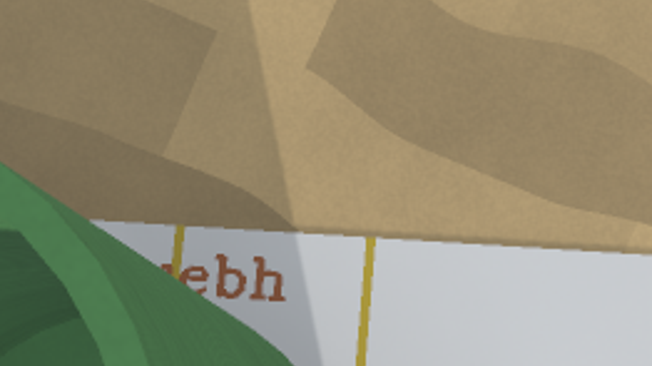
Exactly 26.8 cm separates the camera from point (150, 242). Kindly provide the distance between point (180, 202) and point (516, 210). 7 cm
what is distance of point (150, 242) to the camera 26.8 cm
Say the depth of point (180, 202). 27.1 cm
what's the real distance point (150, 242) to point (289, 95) 4.2 cm
